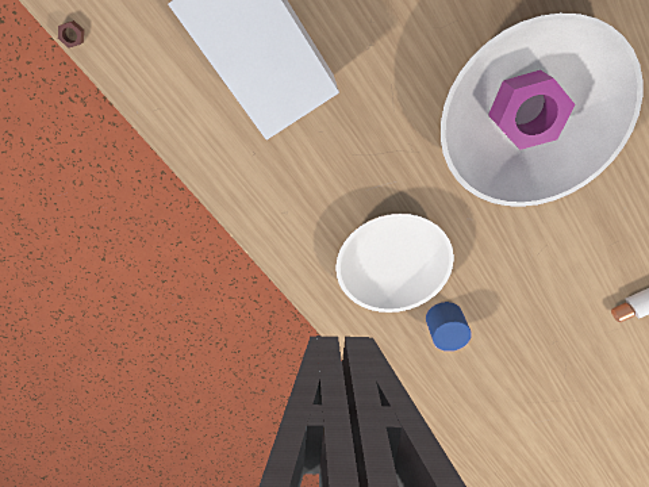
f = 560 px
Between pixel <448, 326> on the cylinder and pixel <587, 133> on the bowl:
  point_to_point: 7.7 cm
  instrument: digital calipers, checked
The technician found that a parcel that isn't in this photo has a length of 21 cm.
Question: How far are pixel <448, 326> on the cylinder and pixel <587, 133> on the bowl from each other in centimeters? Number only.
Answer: 7.7

